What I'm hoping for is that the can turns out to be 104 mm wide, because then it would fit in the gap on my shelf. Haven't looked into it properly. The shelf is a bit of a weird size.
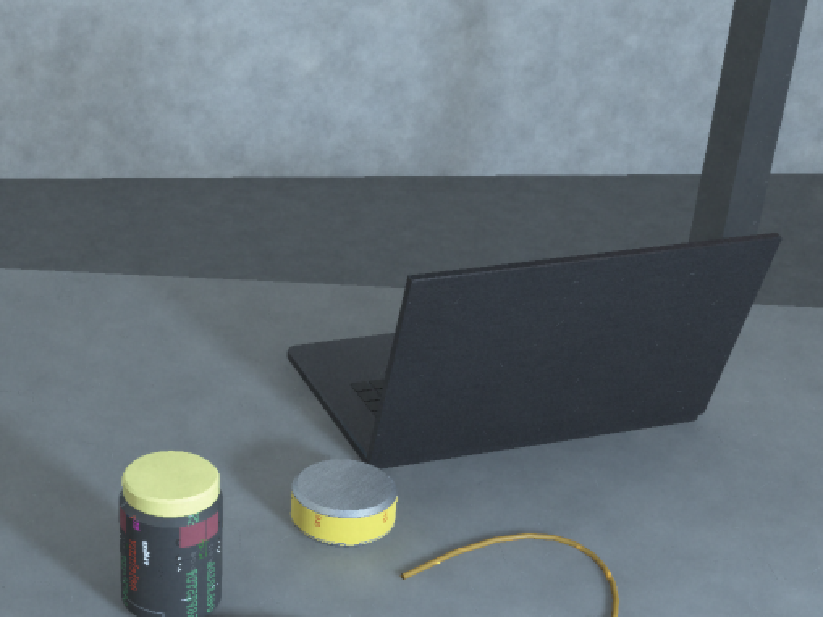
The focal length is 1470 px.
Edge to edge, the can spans 82 mm.
